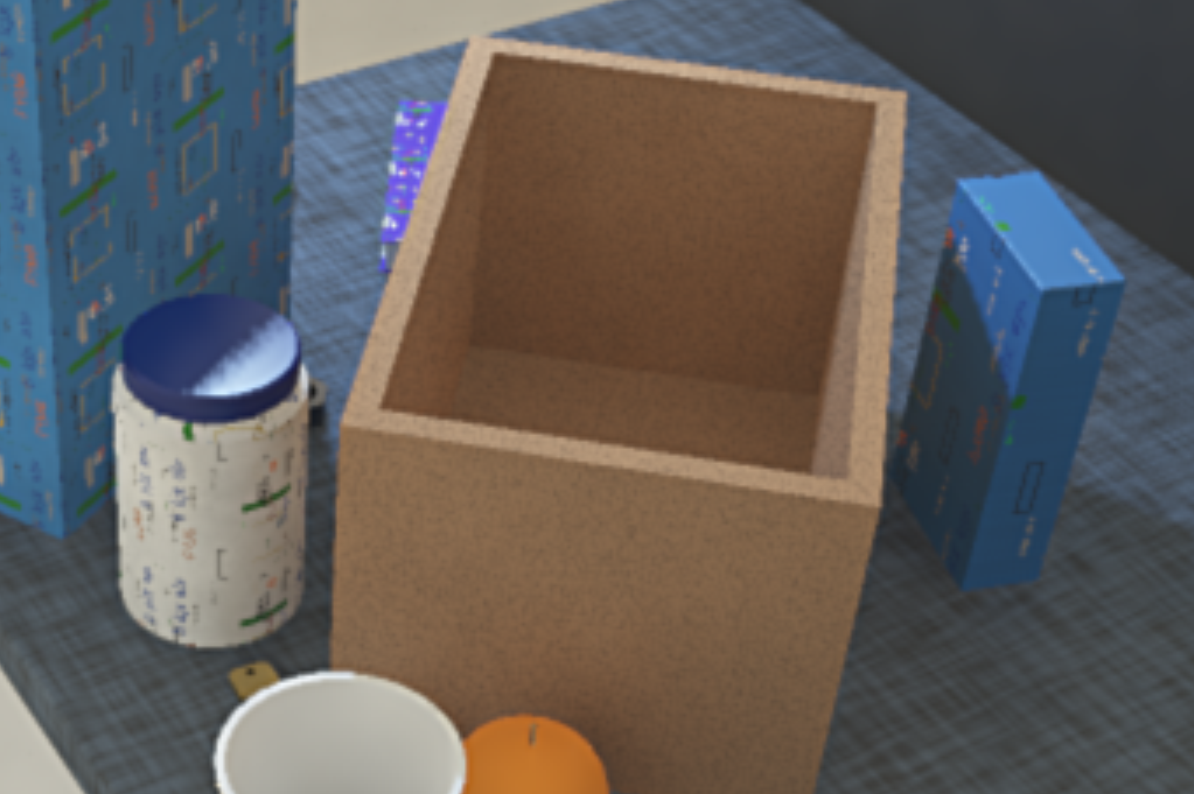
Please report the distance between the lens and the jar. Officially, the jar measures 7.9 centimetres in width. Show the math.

True span ≈ 7.9 cm (from the question)
Edges: (117, 470), (302, 470)
Span in pixels = 302 - 117 = 185 px
Focal length ≈ 2430 px
Distance from the camera = focal length × true span / span in pixels = 2430 × 7.9 / 185 = 103.8 cm
